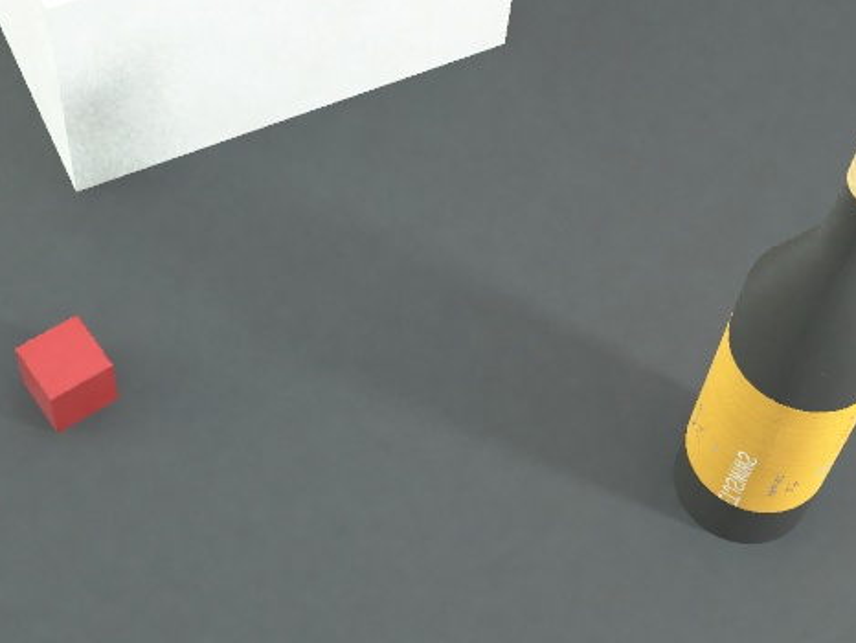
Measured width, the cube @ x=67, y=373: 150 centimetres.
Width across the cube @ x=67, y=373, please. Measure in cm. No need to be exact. That 150 centimetres doesn't fit this picture. I'd estimate 4 centimetres.
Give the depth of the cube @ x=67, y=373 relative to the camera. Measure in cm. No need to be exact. about 97 centimetres
